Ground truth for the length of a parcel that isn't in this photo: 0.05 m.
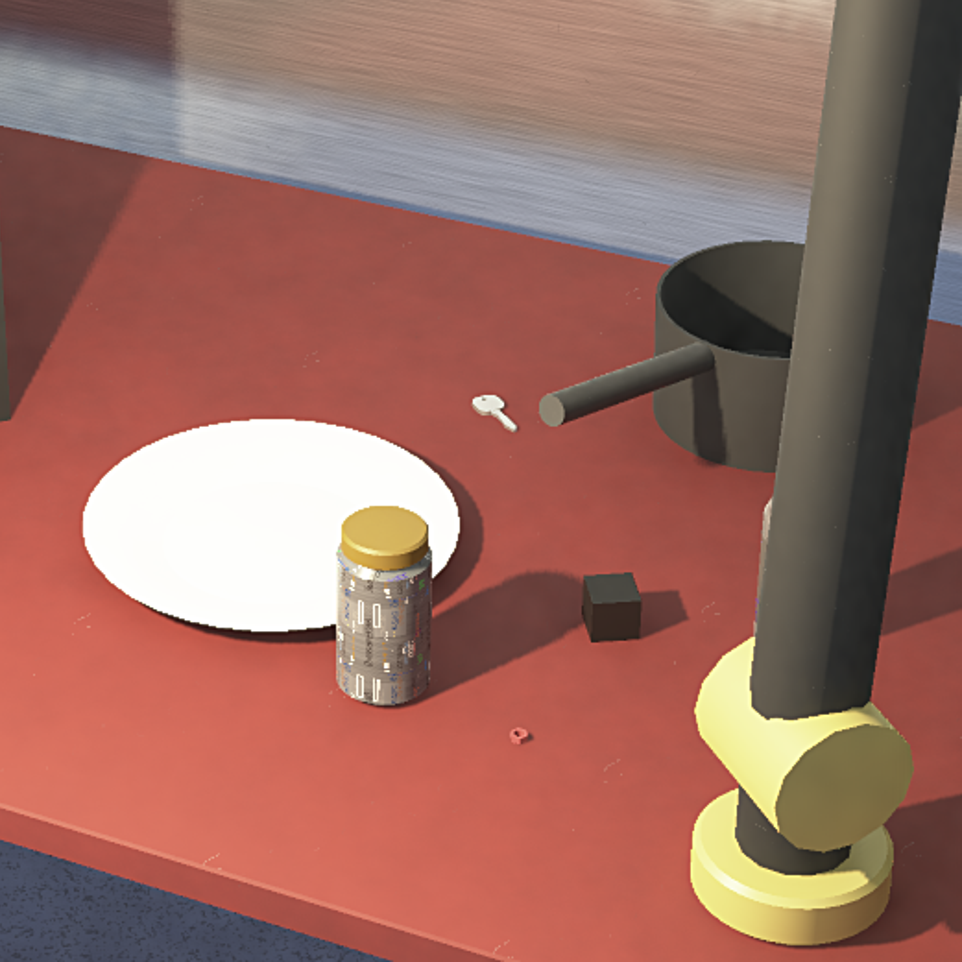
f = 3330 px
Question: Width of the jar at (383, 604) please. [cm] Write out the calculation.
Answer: Distance from the camera ~ 210.5 cm
Opposite edges: (336, 605), (431, 605)
Span in pixels = 431 - 336 = 95 px
True span = distance from the camera * span in pixels / focal length = 210.5 * 95 / 3330 = 6.0 cm
